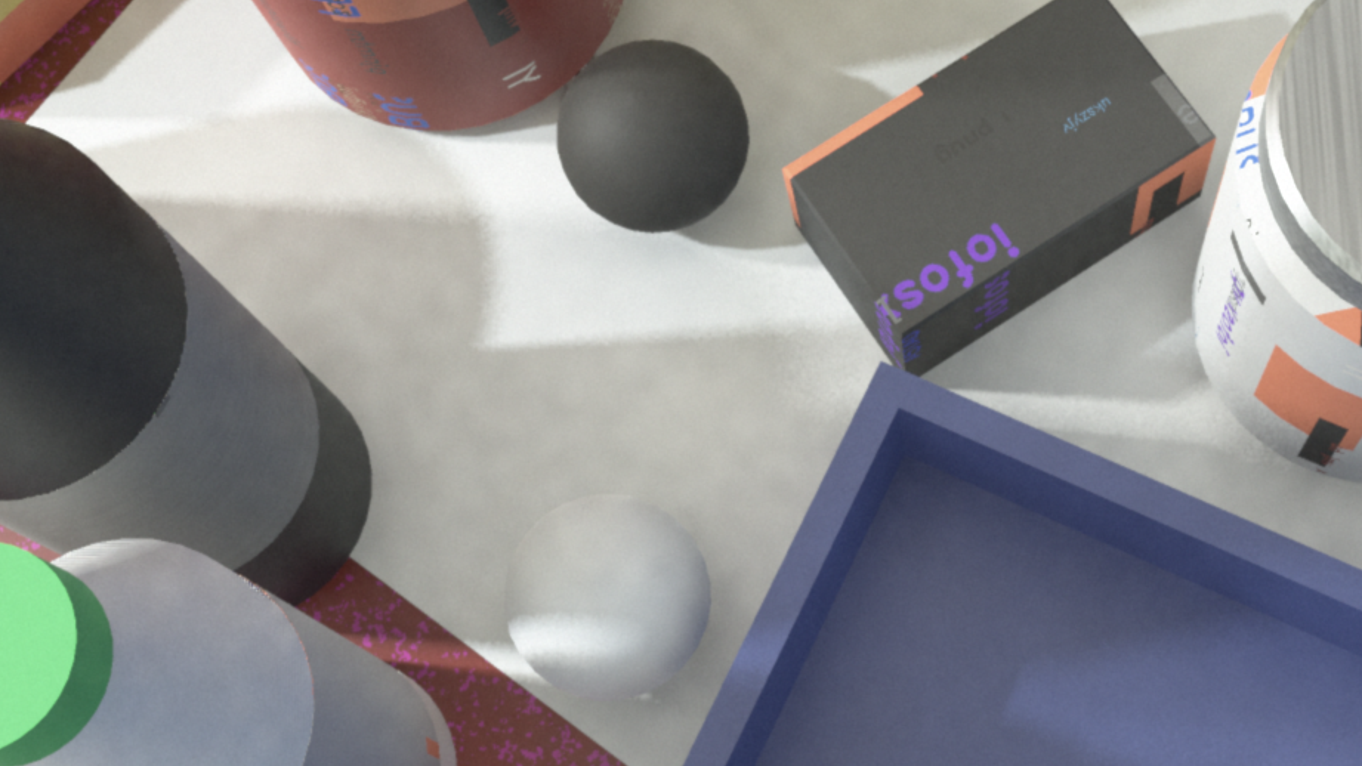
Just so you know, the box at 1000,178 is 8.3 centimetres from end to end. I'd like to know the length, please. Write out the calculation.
True size = 8.3 cm (your figure)
So the length is 8.3 cm.
